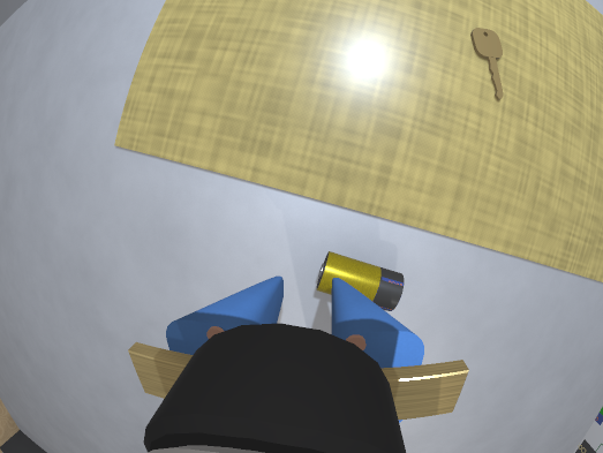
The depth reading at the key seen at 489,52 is 6 inches.
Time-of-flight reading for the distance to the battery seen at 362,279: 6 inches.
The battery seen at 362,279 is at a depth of 6 inches.
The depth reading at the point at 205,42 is 6 inches.
